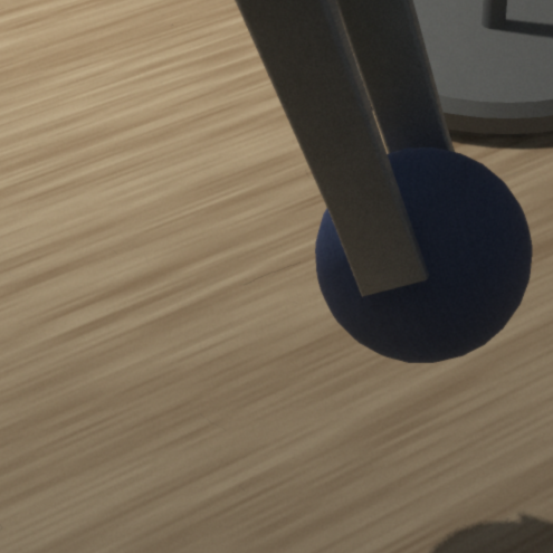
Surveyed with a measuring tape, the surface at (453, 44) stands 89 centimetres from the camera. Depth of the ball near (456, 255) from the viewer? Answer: 55 centimetres
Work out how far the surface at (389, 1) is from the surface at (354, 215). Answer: 10.9 centimetres
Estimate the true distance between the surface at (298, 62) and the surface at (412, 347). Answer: 11.7 centimetres
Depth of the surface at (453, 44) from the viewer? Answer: 89 centimetres
